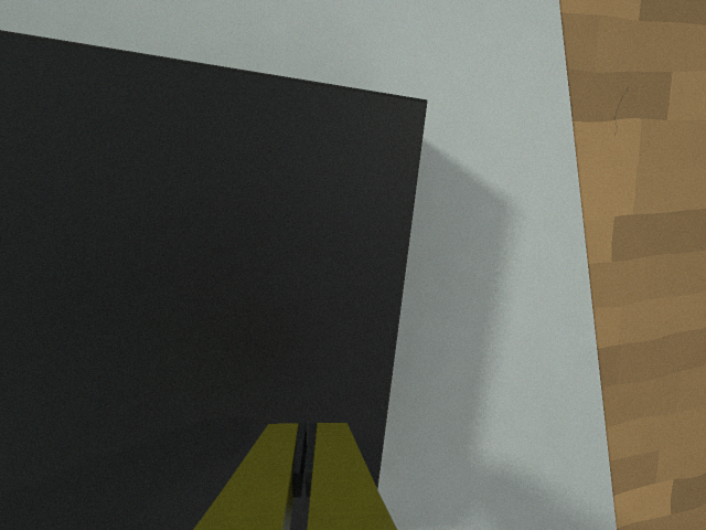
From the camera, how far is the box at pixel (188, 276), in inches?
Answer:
approx. 5.1 in
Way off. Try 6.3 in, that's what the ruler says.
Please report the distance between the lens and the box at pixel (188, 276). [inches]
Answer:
6.3 in
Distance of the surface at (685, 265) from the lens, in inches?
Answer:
approx. 10.9 in
